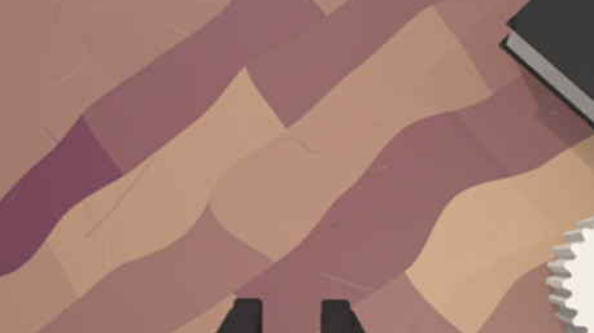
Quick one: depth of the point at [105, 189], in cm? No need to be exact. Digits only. 23
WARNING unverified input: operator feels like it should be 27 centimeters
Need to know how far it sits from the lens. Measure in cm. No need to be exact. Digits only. 23
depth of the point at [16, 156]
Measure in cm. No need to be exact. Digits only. 24
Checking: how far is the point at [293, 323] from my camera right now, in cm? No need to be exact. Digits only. 21
